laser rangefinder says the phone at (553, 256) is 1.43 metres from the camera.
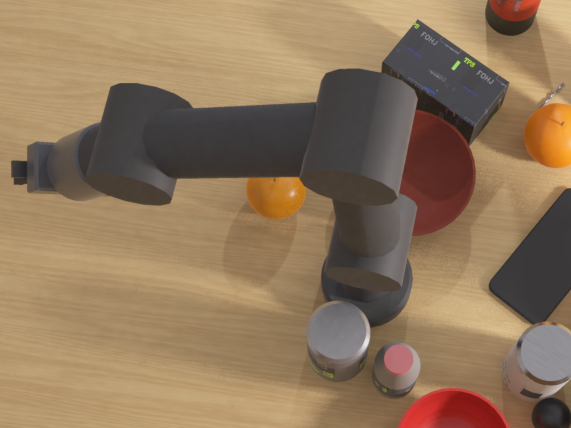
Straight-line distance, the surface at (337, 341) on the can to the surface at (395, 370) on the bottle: 0.07 metres.
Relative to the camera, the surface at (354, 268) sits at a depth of 1.21 metres.
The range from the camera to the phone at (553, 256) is 1.43 metres.
